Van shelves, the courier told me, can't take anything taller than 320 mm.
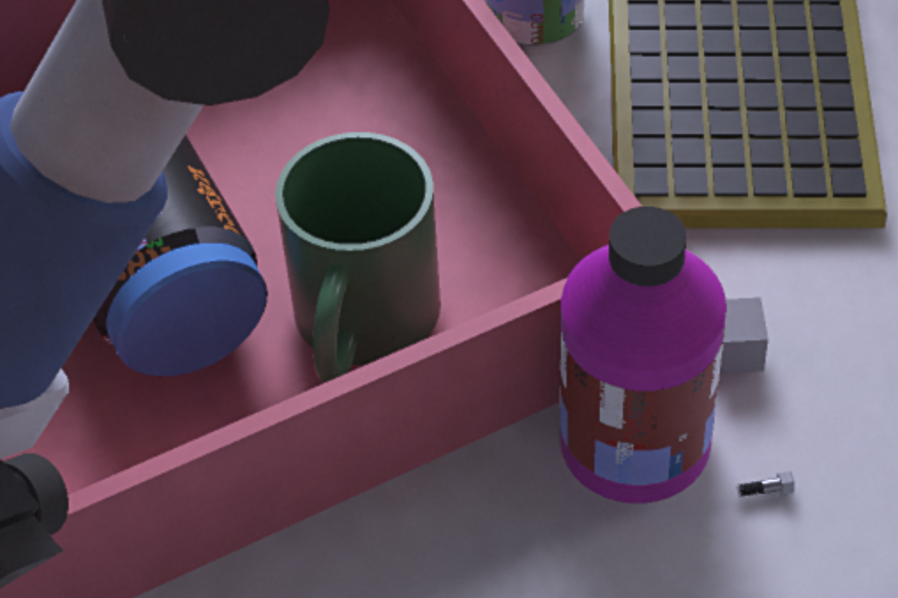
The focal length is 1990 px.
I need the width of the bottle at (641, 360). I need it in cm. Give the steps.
Depth ≈ 80.0 cm
Opposite edges: (562, 353), (721, 356)
Size in pixels = √((721 − 562)² + (356 − 353)²) = 159 px
True size = depth × size in pixels / focal length = 80.0 × 159 / 1990 = 6.4 cm
